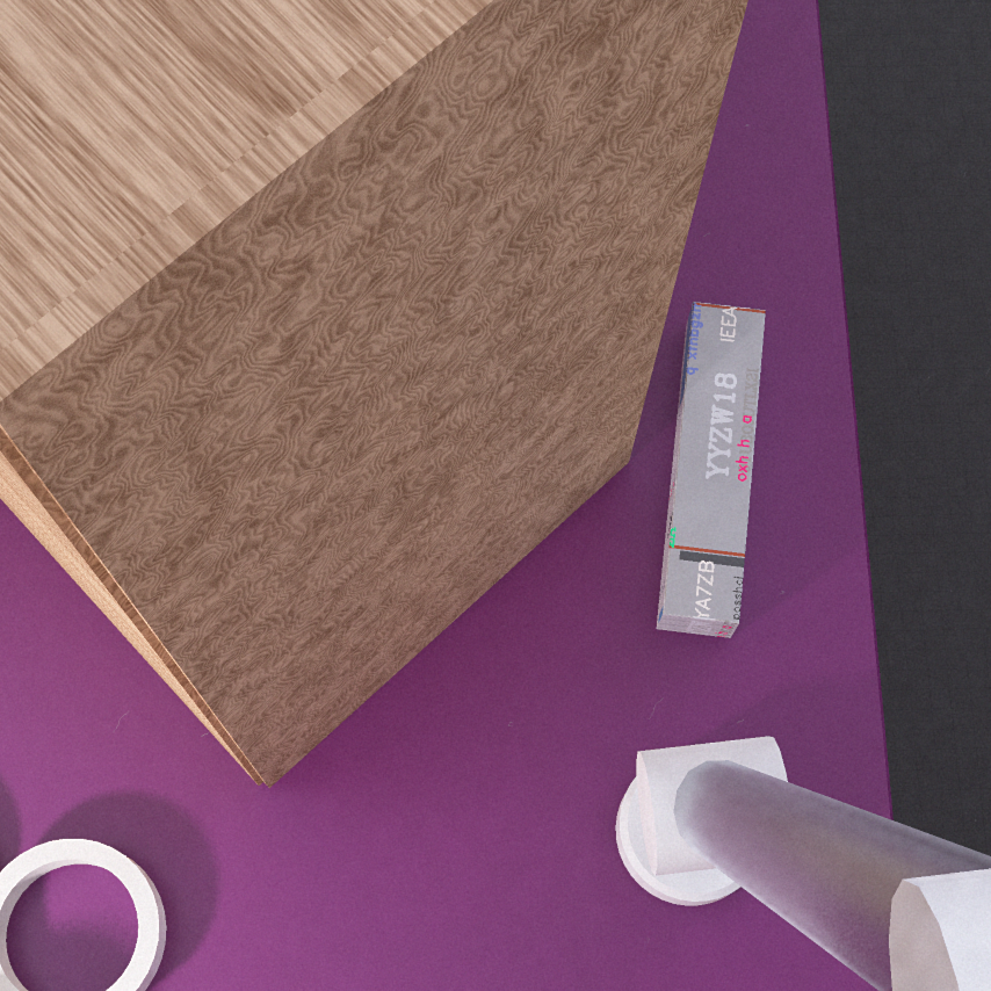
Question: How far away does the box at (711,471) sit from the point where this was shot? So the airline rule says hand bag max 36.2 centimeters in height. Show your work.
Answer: True size: about 4.5 cm
Edge pixels: (672, 466), (750, 473)
Size in the image = sqrt((750 - 672)^2 + (473 - 466)^2) = 78 px
Focal length: about 1820 px
Depth = focal length * true size / size in the image = 1820 * 4.5 / 78 = 105.0 cm
